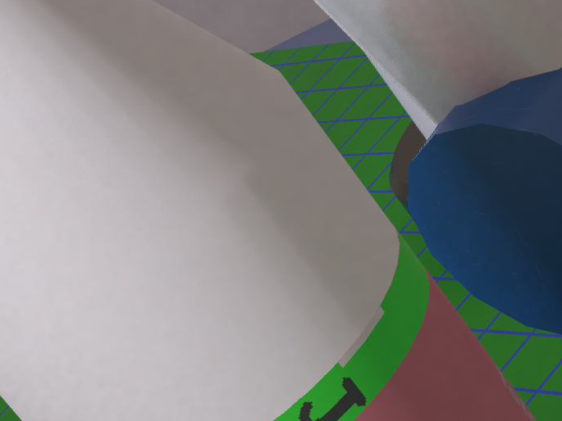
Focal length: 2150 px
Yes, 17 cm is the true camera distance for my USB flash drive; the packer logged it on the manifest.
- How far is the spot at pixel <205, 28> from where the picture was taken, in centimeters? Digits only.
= 319.5
